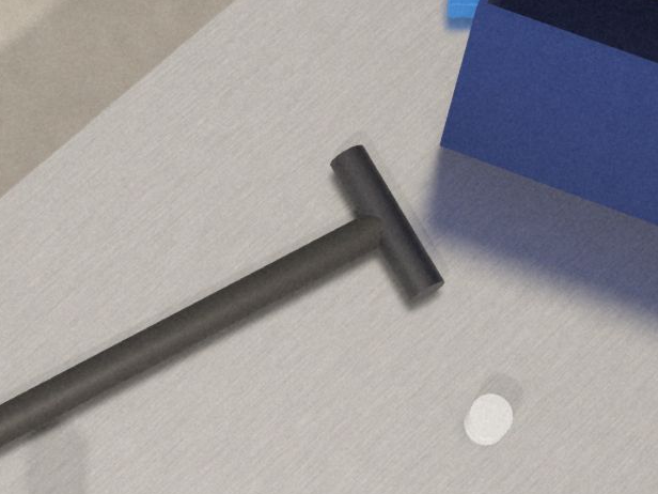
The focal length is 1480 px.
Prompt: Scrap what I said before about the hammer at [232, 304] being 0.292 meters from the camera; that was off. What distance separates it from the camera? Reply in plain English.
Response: Estimated at 0.972 meters.

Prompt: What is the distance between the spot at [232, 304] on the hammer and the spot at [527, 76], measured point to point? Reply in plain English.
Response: That's roughly 0.246 meters.

